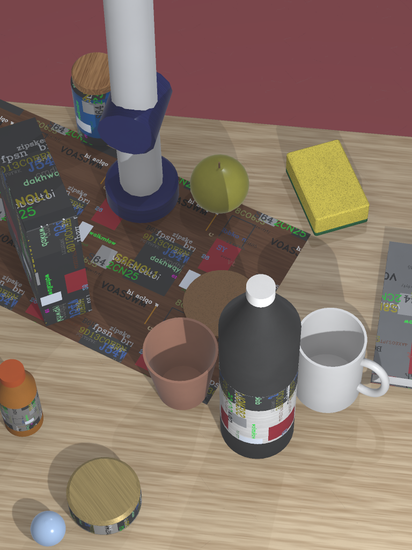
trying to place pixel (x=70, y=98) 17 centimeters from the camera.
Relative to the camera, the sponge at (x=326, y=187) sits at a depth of 189 centimeters.
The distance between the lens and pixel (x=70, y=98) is 284 centimeters.
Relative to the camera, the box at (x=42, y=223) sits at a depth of 166 centimeters.
